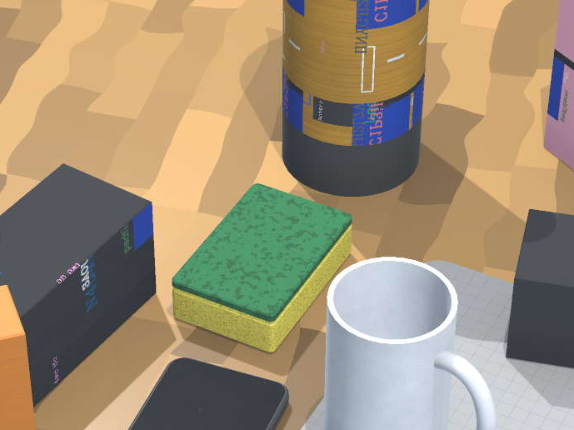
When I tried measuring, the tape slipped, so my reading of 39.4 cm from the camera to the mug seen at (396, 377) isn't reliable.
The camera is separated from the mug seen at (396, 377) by 100.2 cm.
